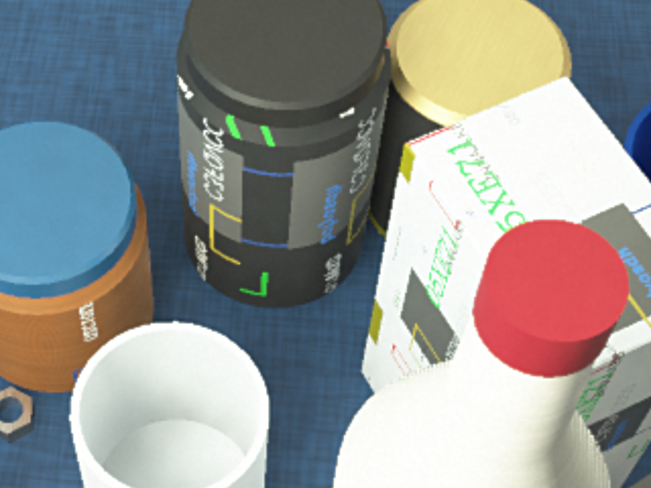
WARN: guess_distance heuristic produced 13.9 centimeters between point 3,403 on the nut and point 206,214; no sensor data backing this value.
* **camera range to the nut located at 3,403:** 60.5 centimeters.
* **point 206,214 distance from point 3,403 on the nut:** 12.1 centimeters.
